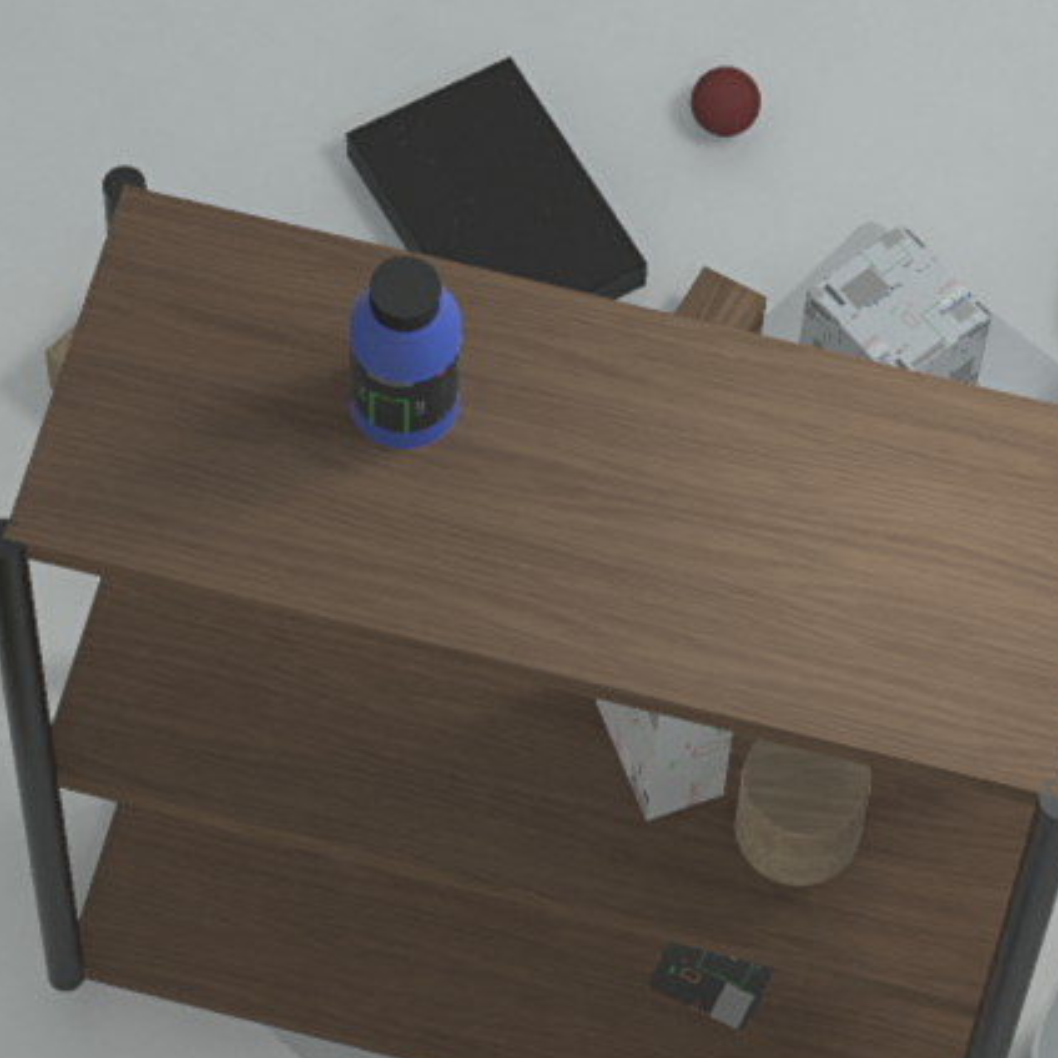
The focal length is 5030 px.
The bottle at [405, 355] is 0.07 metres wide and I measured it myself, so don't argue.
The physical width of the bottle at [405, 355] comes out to 0.07 metres.
